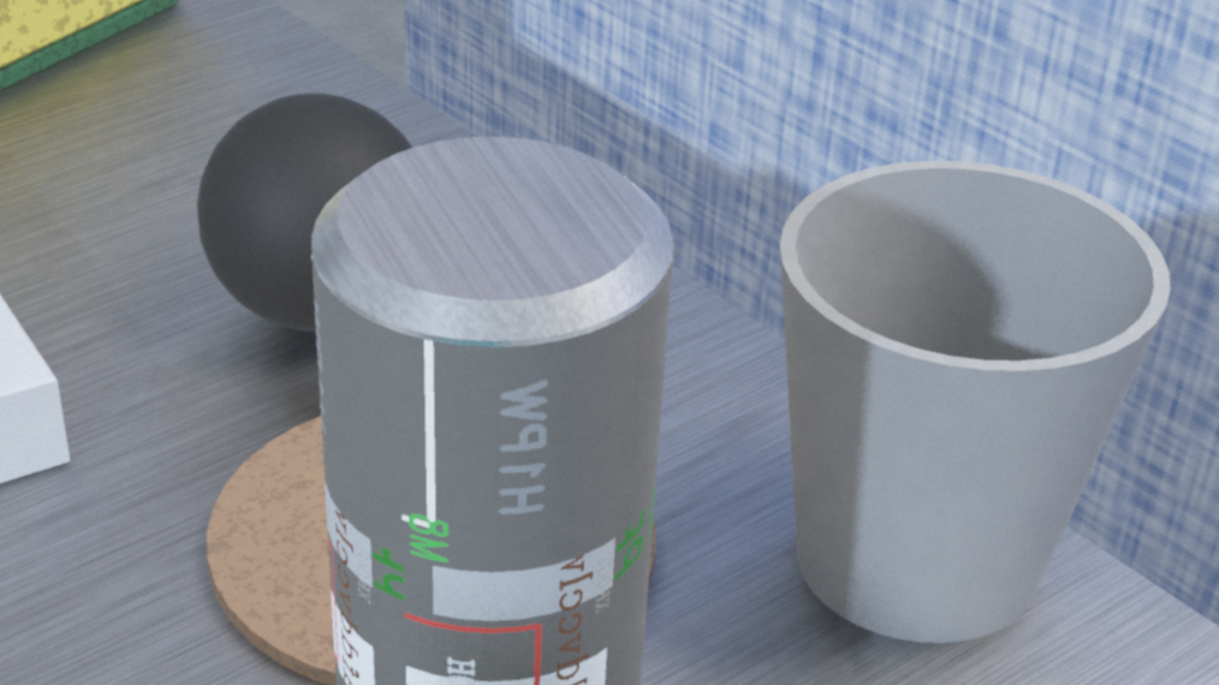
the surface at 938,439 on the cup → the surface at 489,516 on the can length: 0.117 meters
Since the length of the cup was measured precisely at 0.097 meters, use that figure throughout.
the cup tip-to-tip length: 0.097 meters
